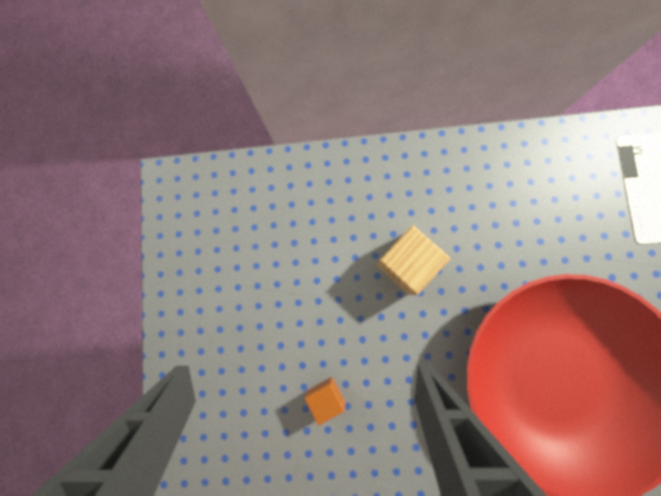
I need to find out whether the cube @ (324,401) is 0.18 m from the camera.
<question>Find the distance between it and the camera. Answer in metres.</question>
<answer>0.237 m</answer>
